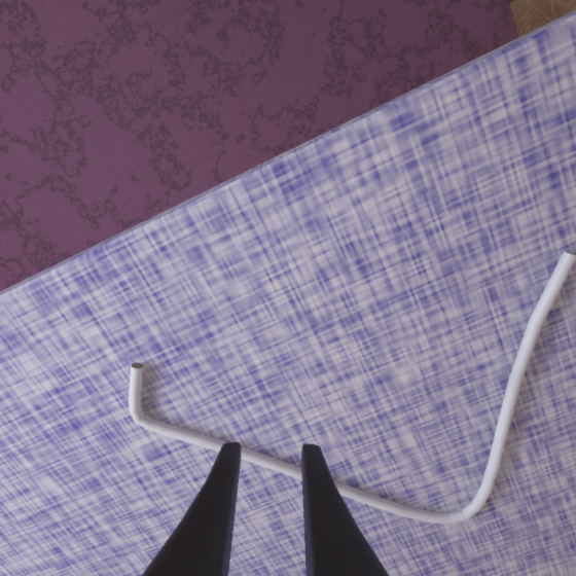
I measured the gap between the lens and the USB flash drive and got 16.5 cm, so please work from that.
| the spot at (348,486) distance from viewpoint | 30.2 cm |
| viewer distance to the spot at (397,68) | 95.2 cm |
